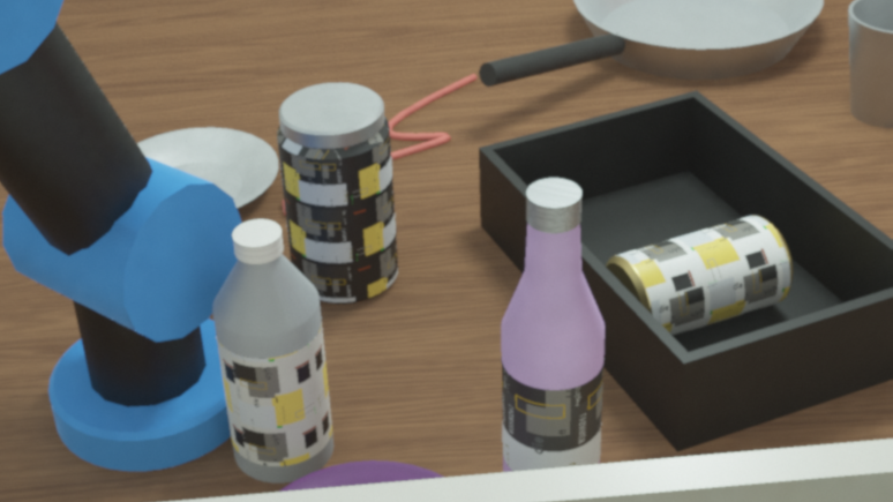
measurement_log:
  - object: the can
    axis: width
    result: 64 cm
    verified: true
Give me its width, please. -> Roughly 64mm. The 64 cm figure must have the wrong number or unit.
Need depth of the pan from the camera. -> 1468mm
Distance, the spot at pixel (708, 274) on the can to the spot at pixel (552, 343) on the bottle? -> 238mm
